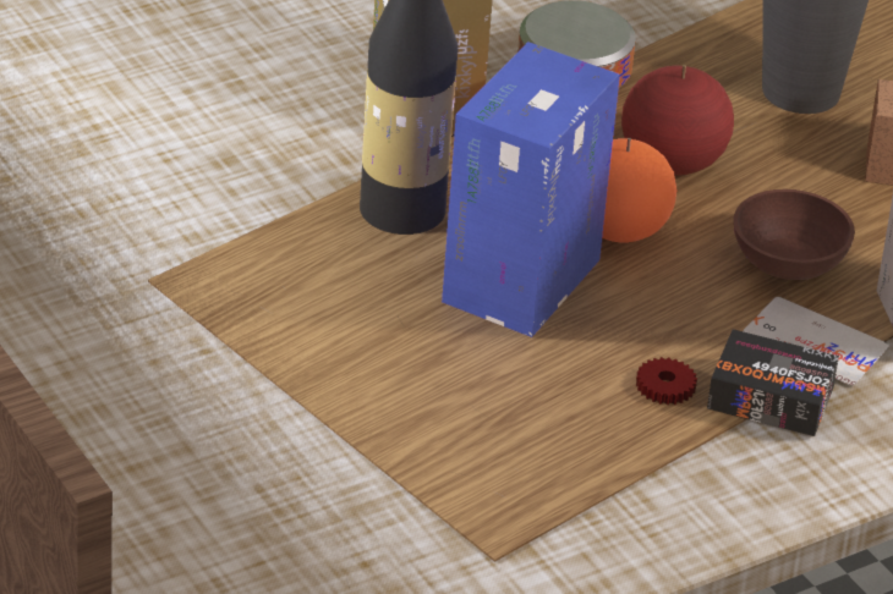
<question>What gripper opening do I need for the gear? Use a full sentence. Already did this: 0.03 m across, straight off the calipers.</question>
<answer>The span of the gear from edge to edge is 0.03 m.</answer>
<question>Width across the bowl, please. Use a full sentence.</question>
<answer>The true width of the bowl is 0.06 m.</answer>
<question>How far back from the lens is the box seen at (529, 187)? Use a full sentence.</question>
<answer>The depth of the box seen at (529, 187) is 1.7 m.</answer>
